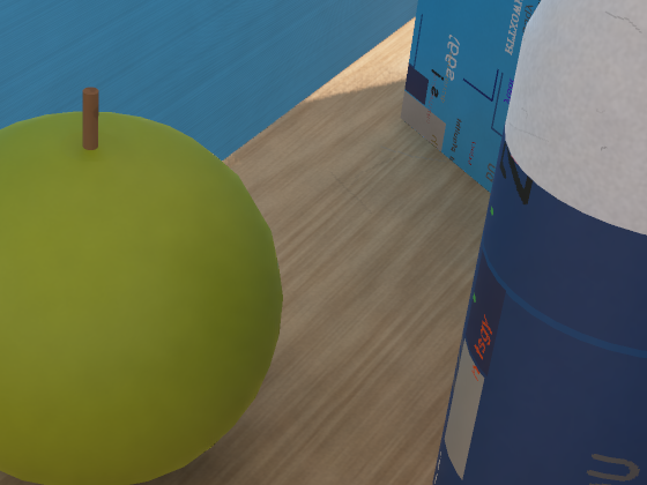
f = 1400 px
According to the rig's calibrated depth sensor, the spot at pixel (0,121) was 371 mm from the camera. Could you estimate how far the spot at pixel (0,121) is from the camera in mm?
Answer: 371 mm
